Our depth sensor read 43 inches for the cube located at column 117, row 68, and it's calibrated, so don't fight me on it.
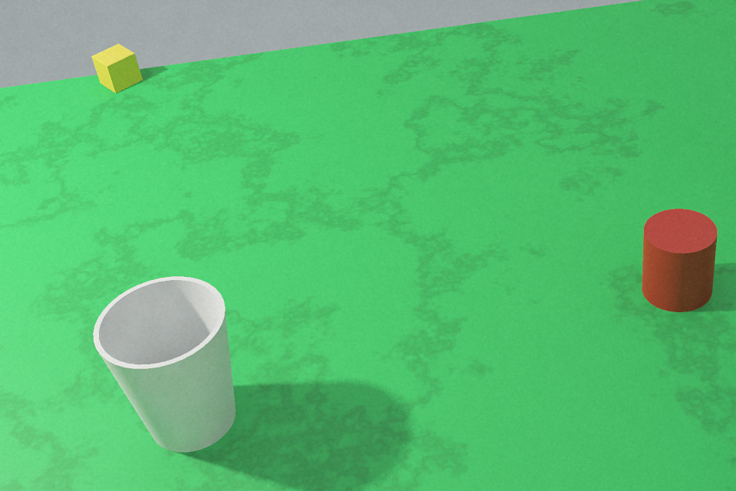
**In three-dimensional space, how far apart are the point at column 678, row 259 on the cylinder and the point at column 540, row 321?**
4.1 inches.

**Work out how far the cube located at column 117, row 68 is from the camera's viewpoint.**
43 inches.

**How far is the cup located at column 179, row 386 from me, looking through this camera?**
26.4 inches.

